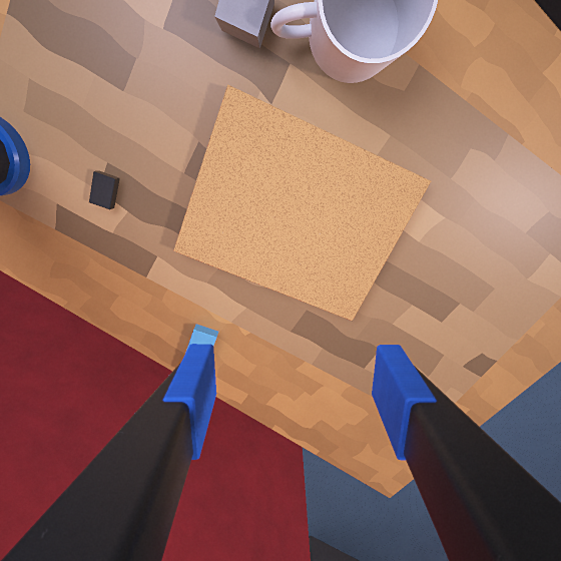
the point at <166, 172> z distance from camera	15.4 in
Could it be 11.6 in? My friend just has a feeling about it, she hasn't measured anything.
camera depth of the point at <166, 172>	15.4 in
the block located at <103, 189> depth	15.1 in
